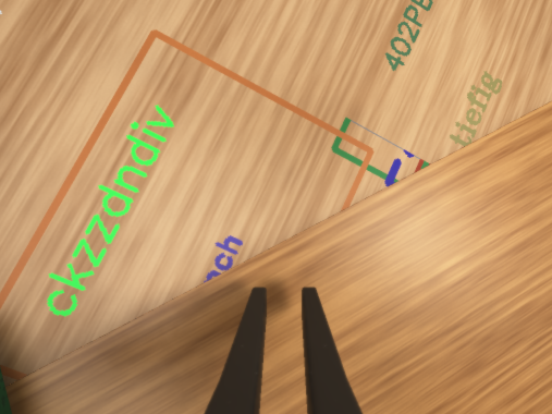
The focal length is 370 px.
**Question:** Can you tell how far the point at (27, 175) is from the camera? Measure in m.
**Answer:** 0.125 metres

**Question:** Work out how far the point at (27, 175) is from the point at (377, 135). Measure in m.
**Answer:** 0.123 metres

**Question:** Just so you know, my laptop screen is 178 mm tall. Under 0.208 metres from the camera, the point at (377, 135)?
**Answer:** yes

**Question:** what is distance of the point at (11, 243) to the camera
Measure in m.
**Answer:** 0.124 metres

